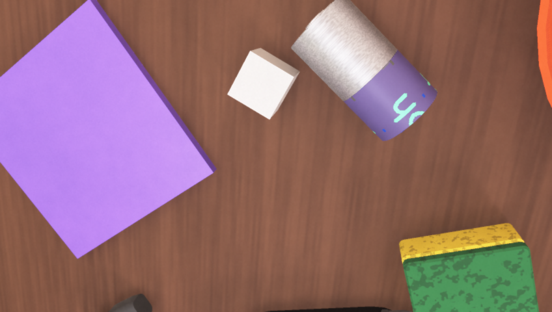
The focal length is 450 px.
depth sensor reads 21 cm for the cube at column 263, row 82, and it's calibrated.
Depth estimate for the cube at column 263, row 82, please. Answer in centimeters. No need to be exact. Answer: 21 cm from the camera.
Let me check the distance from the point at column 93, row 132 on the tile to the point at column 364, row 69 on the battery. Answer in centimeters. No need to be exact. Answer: I get 16 cm.
